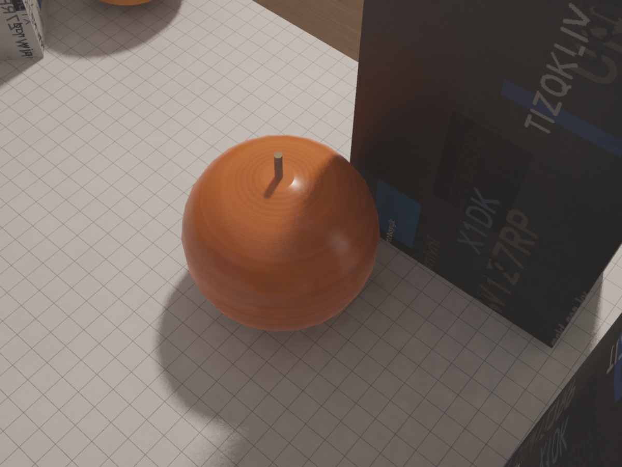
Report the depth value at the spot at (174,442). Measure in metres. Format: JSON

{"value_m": 0.238}

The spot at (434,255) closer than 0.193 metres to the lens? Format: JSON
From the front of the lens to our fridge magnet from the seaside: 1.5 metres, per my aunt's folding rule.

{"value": false}

